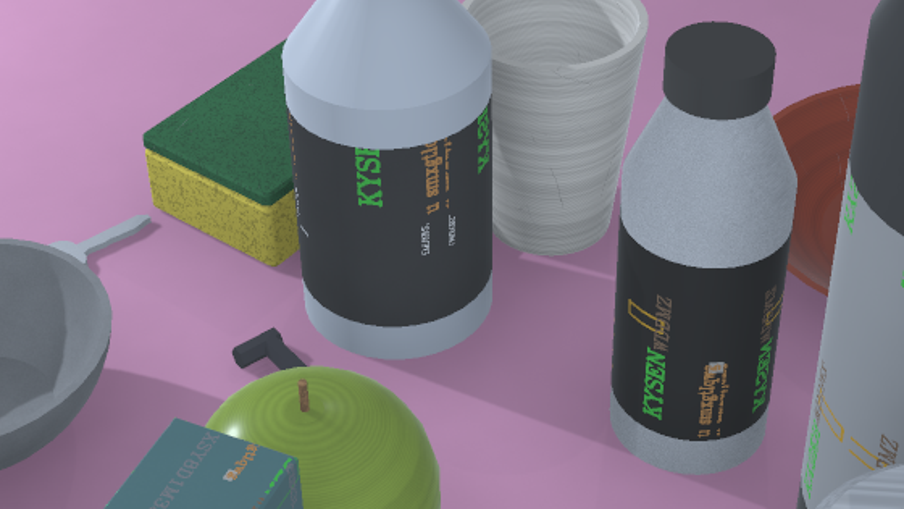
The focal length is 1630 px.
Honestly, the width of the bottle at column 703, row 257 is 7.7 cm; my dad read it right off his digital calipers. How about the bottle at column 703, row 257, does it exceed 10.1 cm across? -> no
